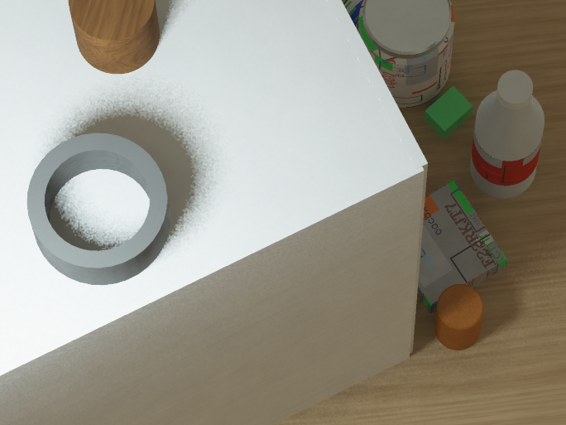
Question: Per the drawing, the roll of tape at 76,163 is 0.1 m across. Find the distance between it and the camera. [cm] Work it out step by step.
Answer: Real span: about 10.0 cm, as given
Endpoints: (32, 229), (166, 188)
Span in the image = sqrt((166 - 32)^2 + (229 - 188)^2) = 140 px
Focal length: about 3540 px
Depth = focal length * real span / span in the image = 3540 * 10.0 / 140 = 252.9 cm
